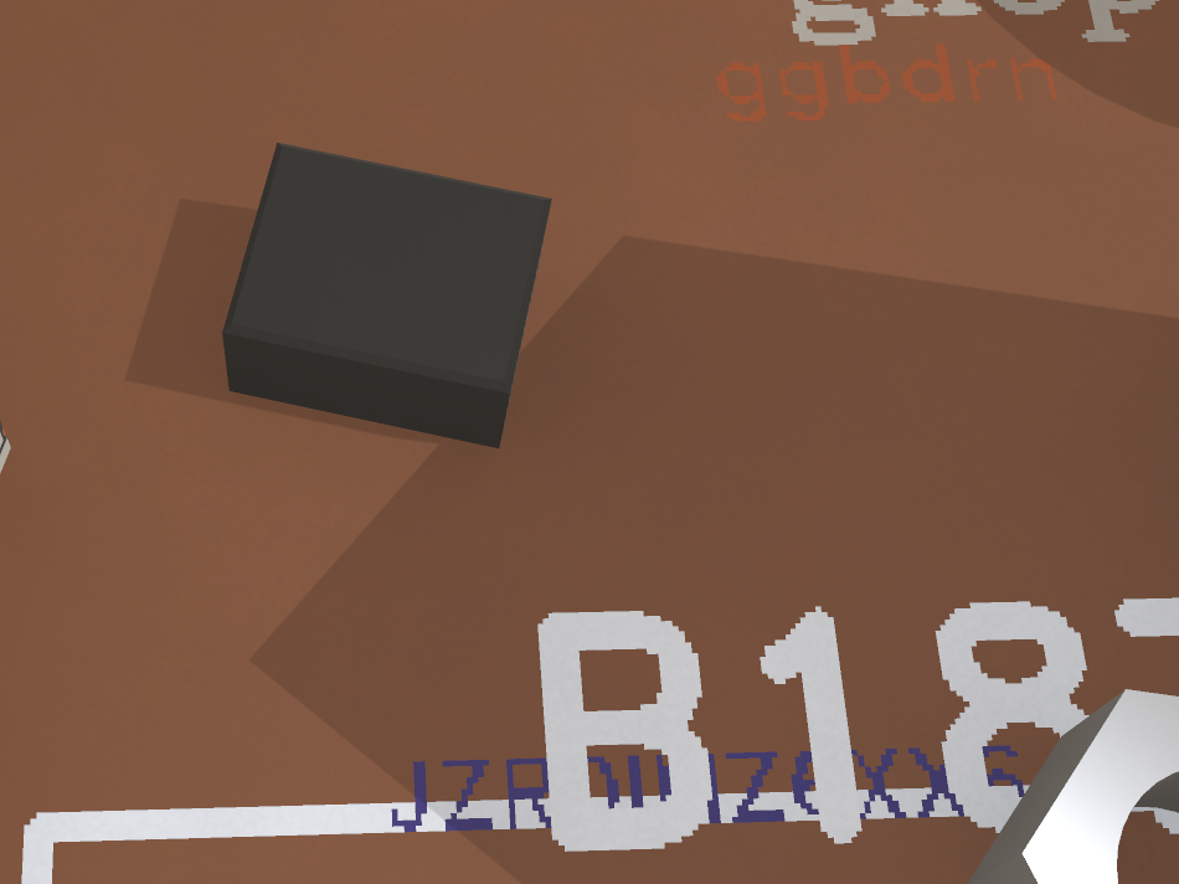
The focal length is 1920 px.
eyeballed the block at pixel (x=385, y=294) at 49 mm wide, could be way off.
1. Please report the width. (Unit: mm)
Approx. 34 mm
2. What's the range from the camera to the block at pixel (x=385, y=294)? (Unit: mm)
Approx. 226 mm
